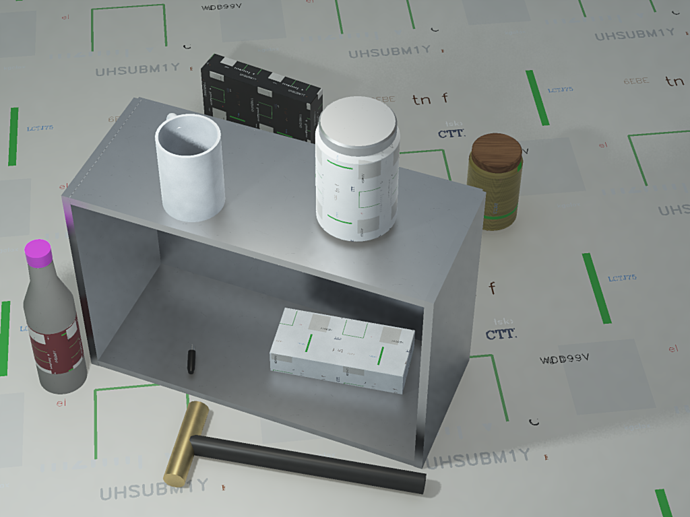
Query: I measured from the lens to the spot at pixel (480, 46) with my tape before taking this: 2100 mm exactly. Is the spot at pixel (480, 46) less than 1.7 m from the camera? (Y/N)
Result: N
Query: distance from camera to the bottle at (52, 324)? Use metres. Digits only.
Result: 1.6
